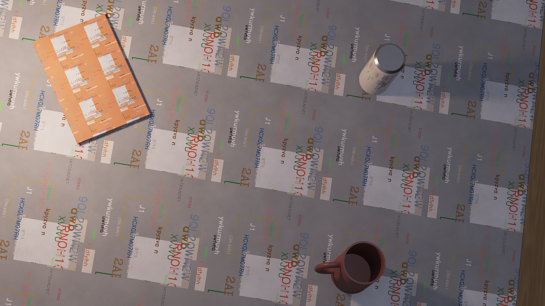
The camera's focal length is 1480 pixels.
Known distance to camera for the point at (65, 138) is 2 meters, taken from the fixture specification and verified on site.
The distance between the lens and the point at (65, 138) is 2 meters.
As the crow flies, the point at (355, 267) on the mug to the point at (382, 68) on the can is 0.3 meters.
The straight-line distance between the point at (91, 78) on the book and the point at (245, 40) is 0.2 meters.
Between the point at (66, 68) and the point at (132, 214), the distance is 0.2 meters.
